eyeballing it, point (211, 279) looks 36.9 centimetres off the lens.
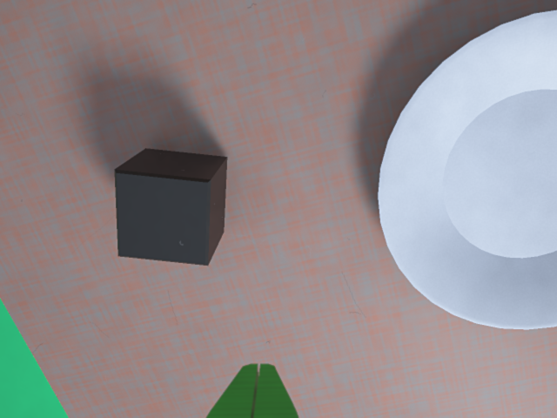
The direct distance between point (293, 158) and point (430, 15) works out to 9.2 centimetres.
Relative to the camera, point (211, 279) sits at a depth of 27.1 centimetres.
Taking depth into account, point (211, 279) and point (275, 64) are 12.3 centimetres apart.
